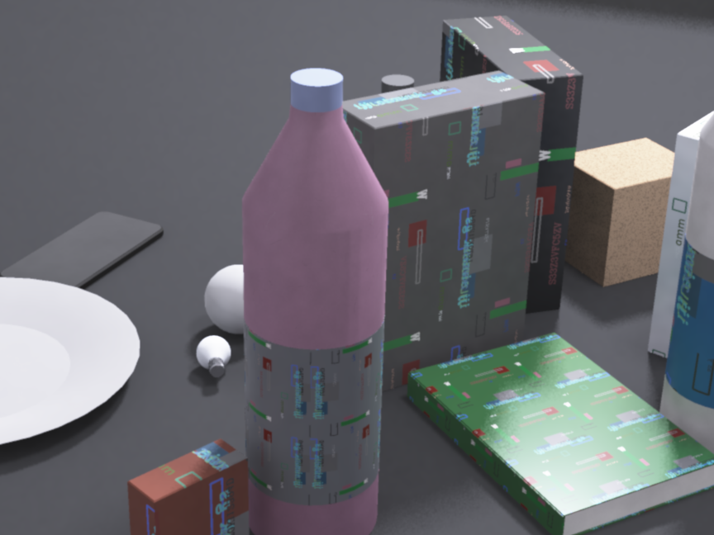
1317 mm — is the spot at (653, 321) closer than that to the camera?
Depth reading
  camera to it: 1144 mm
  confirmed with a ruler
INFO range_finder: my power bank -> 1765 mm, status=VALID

Yep

